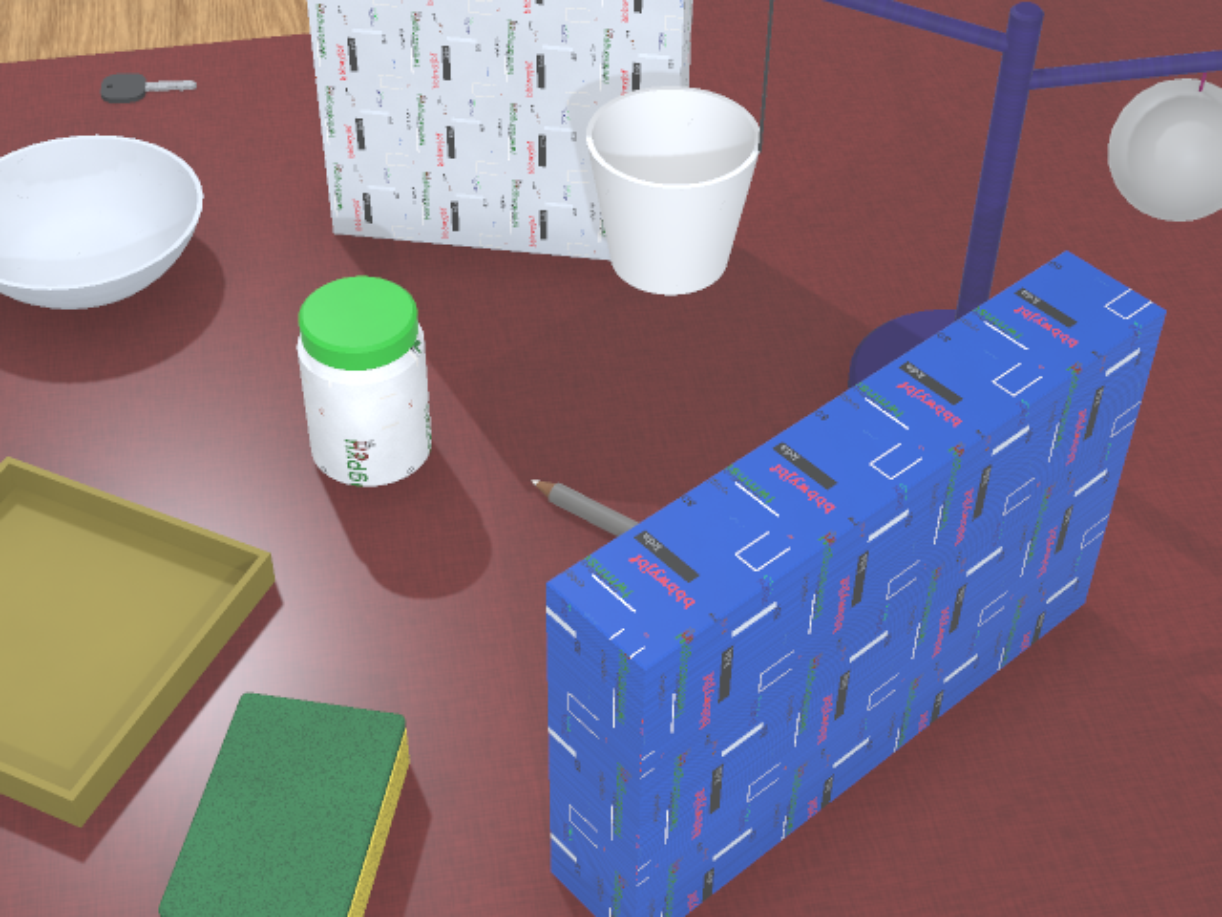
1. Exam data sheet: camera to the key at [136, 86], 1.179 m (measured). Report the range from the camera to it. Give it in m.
1.179 m
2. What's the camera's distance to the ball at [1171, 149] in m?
roughly 0.846 m
